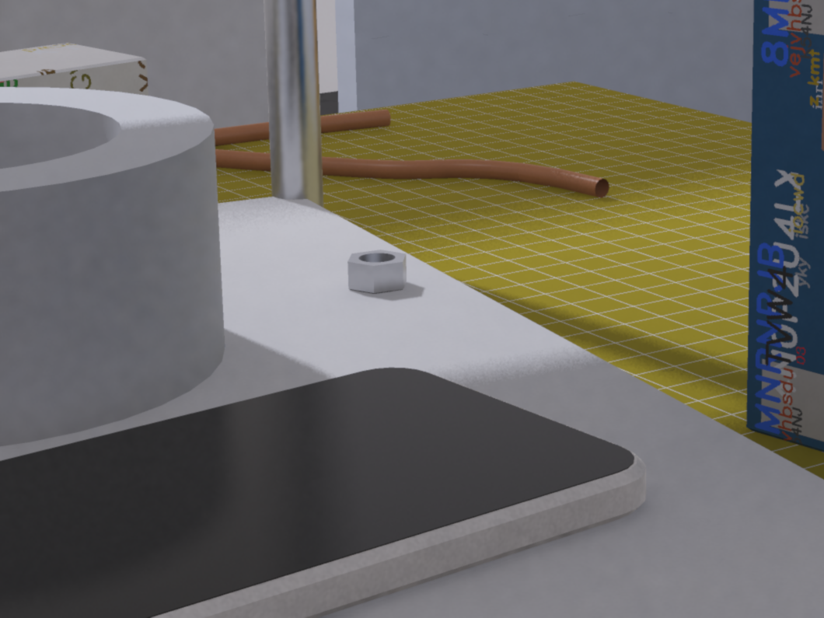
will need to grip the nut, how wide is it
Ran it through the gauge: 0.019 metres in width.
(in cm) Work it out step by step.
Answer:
Actual size ≈ 1.9 cm (from the question)
So the width is 1.9 cm.
